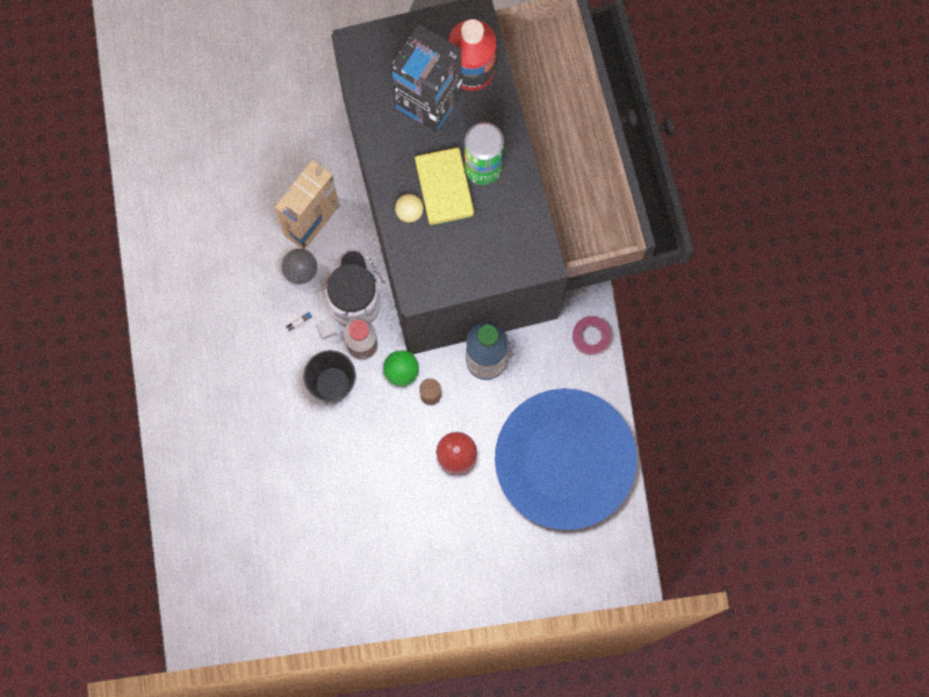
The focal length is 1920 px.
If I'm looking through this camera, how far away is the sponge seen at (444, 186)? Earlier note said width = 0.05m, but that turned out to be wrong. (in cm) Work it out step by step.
Physical size ≈ 6.3 cm
Edges: (423, 191), (466, 181)
Size in pixels = √((466 - 423)² + (191 - 181)²) = 44 px
Depth = focal length × physical size / size in pixels = 1920 × 6.3 / 44 = 274.9 cm
